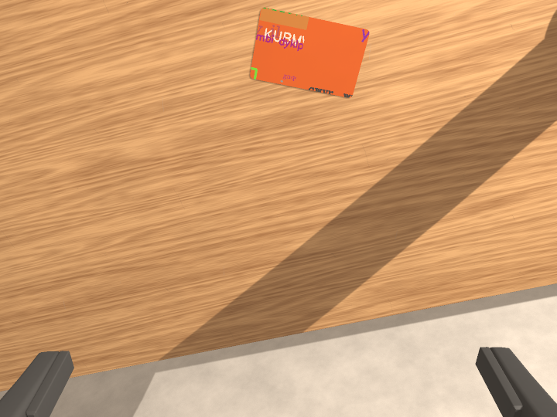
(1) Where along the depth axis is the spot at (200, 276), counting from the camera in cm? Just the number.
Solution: 45.4
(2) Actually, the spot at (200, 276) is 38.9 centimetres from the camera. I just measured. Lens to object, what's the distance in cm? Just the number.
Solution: 38.9
